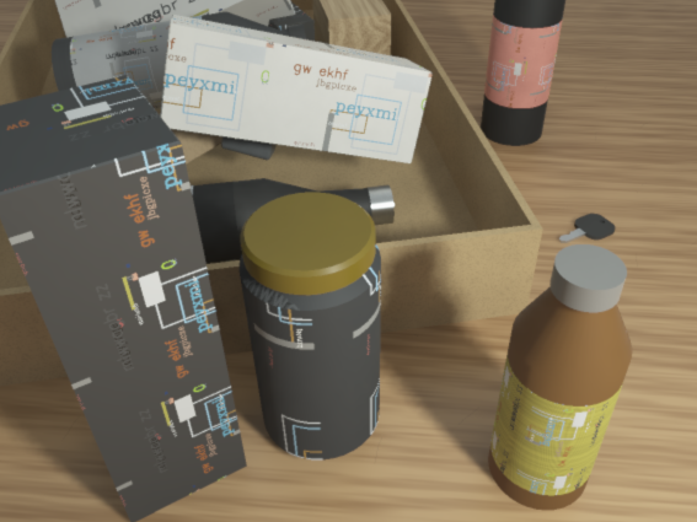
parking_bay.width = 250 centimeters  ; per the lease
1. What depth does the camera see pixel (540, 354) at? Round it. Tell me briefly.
Measured from the camera, pixel (540, 354) is 31 centimeters away.
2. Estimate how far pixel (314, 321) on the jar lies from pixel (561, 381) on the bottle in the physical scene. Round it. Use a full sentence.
The 3D distance between pixel (561, 381) on the bottle and pixel (314, 321) on the jar comes to 11 centimeters.
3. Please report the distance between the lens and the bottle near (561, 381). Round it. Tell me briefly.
The scene depth at the bottle near (561, 381) is 31 centimeters.
